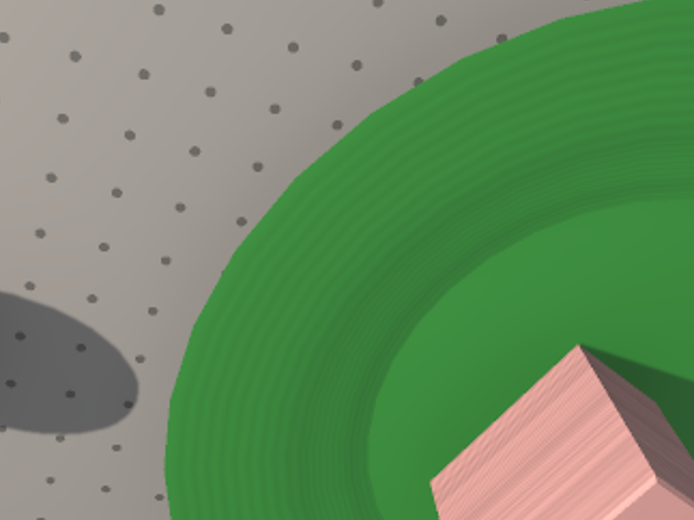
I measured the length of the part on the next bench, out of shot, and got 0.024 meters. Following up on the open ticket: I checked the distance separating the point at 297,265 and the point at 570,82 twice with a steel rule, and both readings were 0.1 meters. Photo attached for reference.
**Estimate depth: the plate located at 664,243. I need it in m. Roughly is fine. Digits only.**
0.29

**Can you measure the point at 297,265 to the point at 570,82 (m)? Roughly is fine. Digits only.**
0.1

